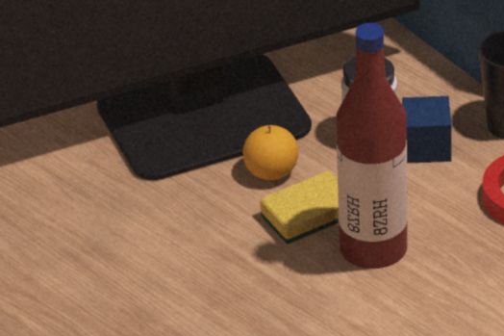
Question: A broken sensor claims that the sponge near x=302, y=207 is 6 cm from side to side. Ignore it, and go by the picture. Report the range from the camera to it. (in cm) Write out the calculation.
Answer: Physical size ≈ 8.3 cm
Edge pixels: (268, 223), (336, 195)
Apparent size = √((336 - 268)² + (223 - 195)²) = 74 px
Focal length ≈ 3150 px
Distance = focal length × physical size / apparent size = 3150 × 8.3 / 74 = 353.3 cm
